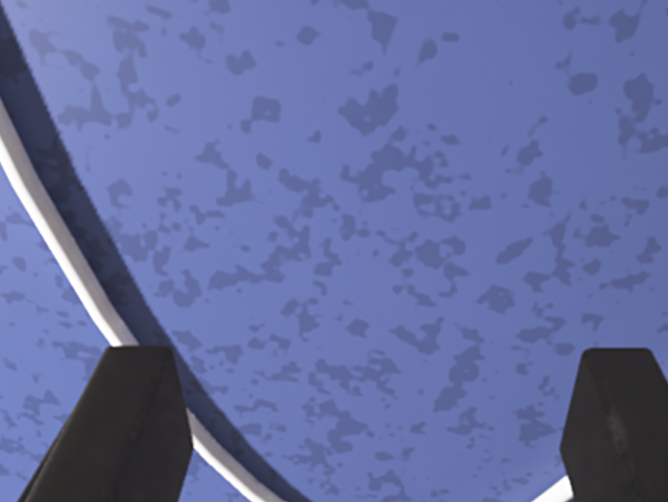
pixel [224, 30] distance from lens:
14.4 cm
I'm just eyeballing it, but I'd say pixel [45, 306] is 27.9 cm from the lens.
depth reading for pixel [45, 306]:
18.6 cm
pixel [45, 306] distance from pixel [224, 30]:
9.5 cm
